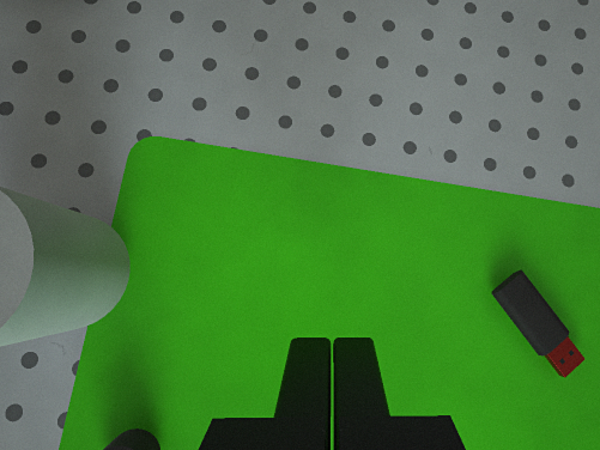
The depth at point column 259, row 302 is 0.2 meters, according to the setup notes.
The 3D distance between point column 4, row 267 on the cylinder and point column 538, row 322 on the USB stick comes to 0.186 meters.
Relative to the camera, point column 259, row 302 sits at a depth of 0.2 meters.
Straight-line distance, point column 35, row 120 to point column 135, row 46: 0.051 meters.
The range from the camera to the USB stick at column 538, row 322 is 0.194 meters.
